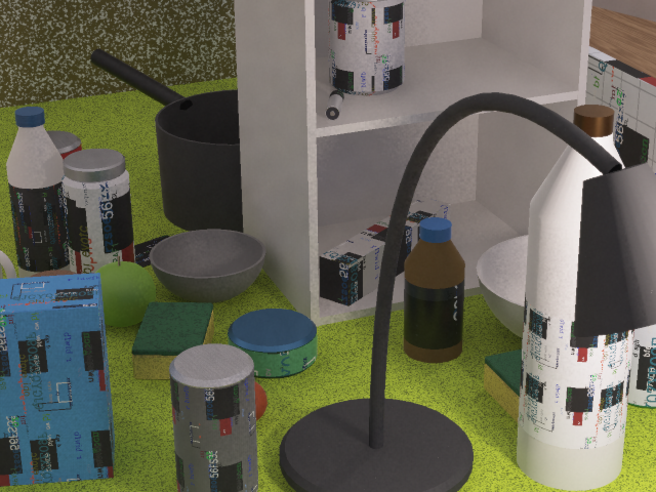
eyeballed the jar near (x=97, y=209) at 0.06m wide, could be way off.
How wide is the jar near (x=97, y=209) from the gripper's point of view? 0.07m
